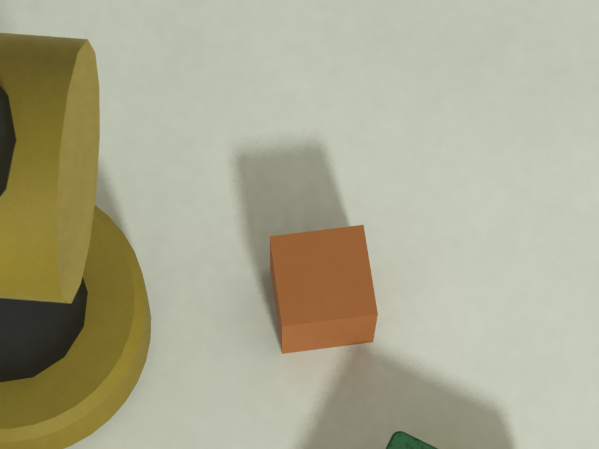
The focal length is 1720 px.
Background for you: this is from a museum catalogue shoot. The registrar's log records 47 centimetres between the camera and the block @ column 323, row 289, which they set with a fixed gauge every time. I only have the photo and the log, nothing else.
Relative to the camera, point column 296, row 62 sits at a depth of 52 centimetres.
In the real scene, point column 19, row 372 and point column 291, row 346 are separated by 8 centimetres, point to point.
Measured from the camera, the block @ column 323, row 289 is 47 centimetres away.
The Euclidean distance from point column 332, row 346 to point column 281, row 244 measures 4 centimetres.
